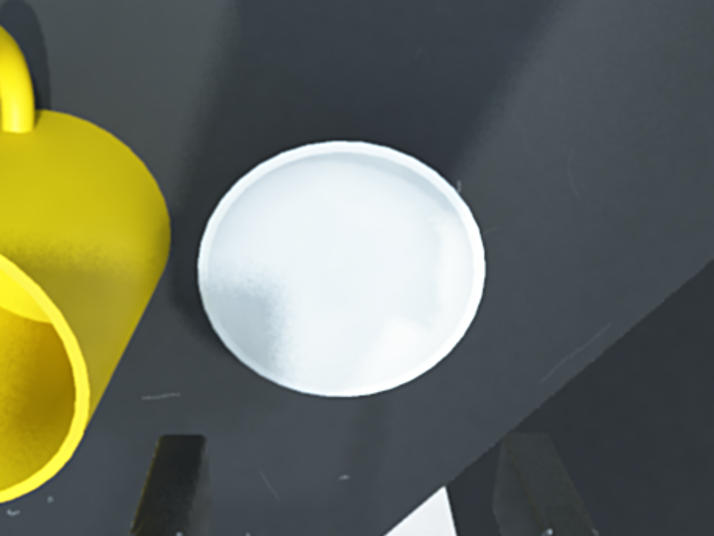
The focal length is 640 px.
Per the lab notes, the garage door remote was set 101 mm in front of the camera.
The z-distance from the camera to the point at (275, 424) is 283 mm.
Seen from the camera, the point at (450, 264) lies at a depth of 234 mm.
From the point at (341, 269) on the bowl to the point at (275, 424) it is 83 mm.
